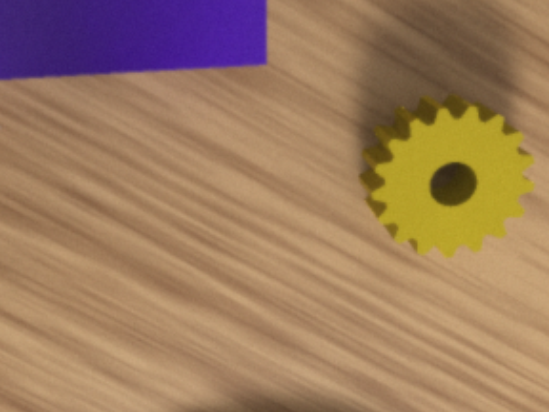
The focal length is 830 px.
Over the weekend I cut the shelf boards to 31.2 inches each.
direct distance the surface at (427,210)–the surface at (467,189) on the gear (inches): 0.3
